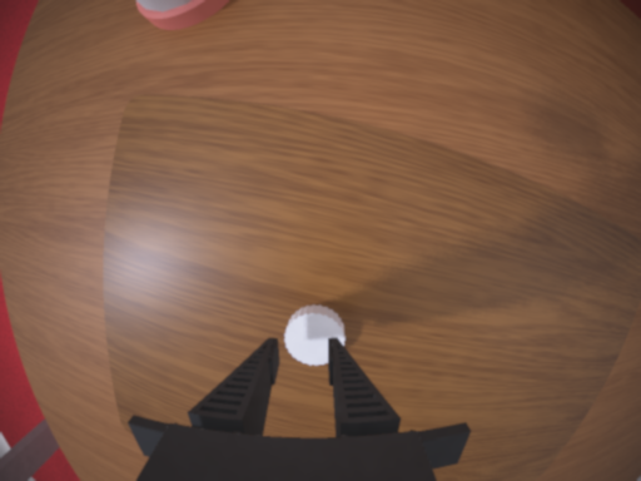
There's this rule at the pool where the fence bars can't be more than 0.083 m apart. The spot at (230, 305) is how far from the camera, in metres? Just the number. 0.197
